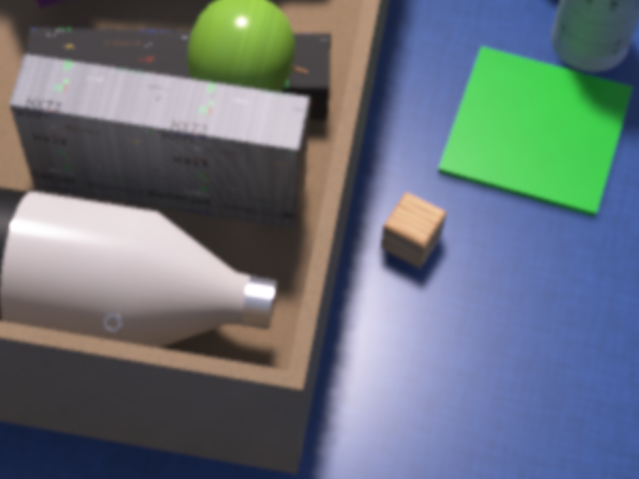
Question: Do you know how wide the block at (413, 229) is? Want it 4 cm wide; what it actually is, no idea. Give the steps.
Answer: Depth ≈ 89.9 cm
Endpoints: (389, 218), (435, 240)
Size in pixels = √((435 − 389)² + (240 − 218)²) = 51 px
Focal length ≈ 1420 px
Actual size = depth × size in pixels / focal length = 89.9 × 51 / 1420 = 3.2 cm
